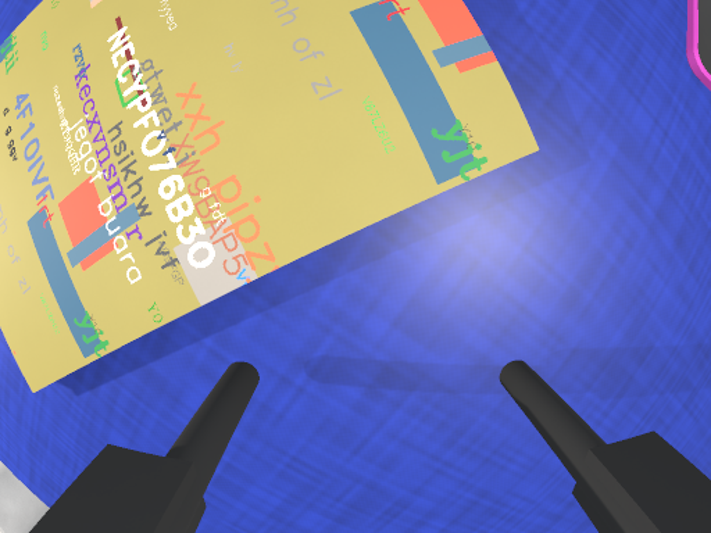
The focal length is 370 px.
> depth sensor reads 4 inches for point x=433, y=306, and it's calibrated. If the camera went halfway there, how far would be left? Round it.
2 inches
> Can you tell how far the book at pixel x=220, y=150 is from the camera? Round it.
3 inches
